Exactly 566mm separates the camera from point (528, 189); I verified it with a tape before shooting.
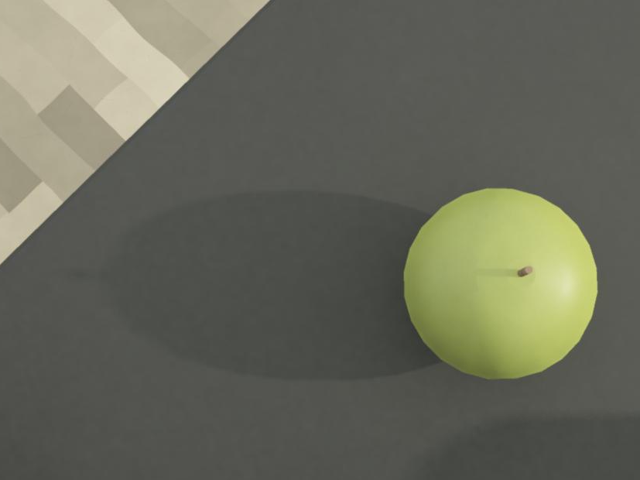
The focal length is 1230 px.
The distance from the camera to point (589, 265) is 500mm.
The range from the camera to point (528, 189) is 566mm.
